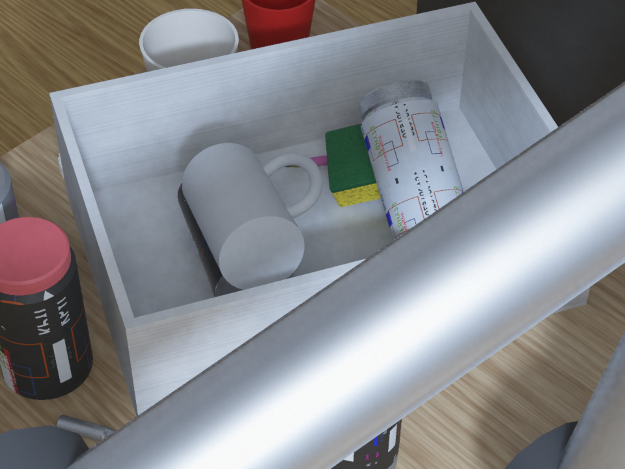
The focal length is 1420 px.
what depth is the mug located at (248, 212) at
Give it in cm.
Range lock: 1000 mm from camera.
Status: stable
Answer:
100 cm.
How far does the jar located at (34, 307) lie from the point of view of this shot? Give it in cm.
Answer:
98.6 cm.
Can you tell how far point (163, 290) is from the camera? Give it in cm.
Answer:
114.2 cm.
